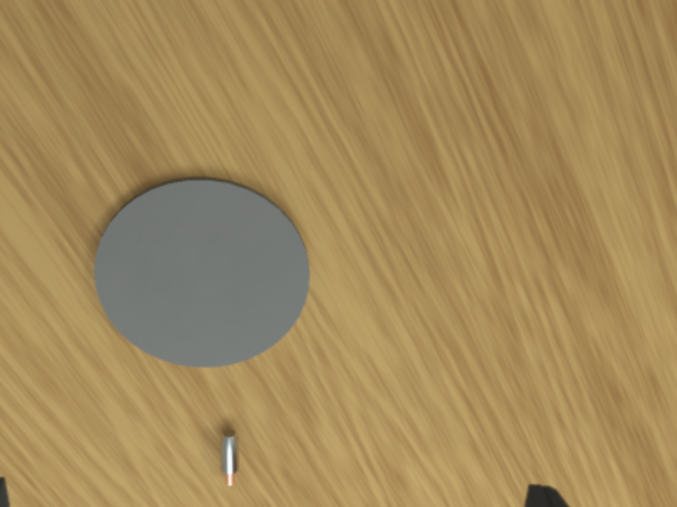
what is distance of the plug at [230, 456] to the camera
464 mm
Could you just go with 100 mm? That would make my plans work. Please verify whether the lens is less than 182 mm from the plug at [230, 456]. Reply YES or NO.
NO
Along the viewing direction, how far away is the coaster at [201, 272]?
418 mm
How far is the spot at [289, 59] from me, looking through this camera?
378 mm
